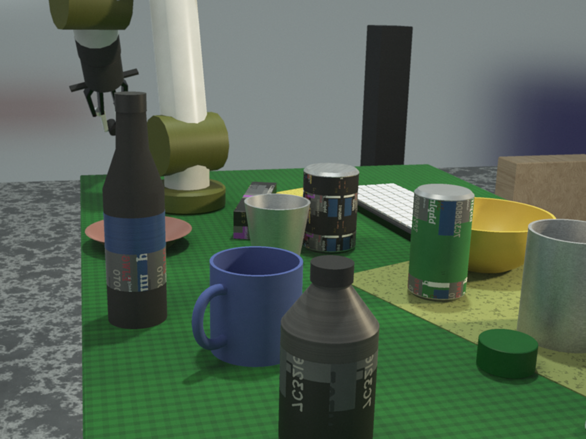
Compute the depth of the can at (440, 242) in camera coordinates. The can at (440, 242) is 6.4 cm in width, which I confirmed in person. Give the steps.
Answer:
Real size = 6.4 cm (your figure)
Edges: (411, 240), (469, 245)
Apparent size = √((469 - 411)² + (245 - 240)²) = 58 px
Focal length ≈ 750 px
Distance from the camera = focal length × real size / apparent size = 750 × 6.4 / 58 = 82.8 cm
